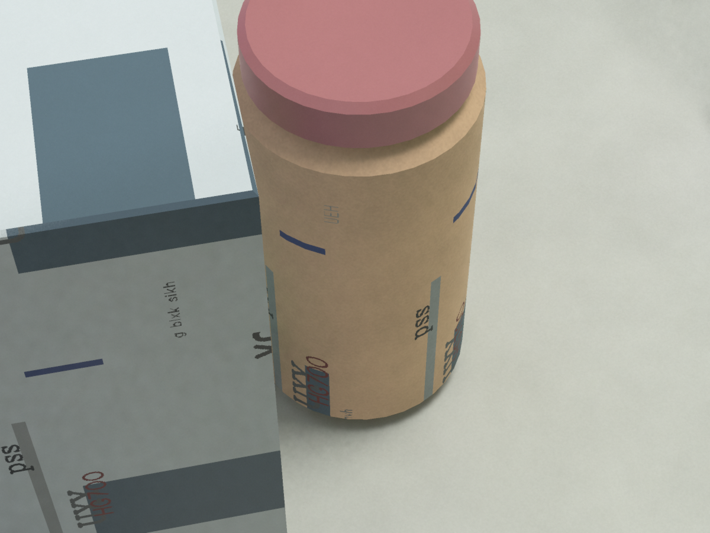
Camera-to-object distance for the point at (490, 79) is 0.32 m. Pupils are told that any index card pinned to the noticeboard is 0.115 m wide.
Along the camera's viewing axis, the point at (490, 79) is 0.32 m out.
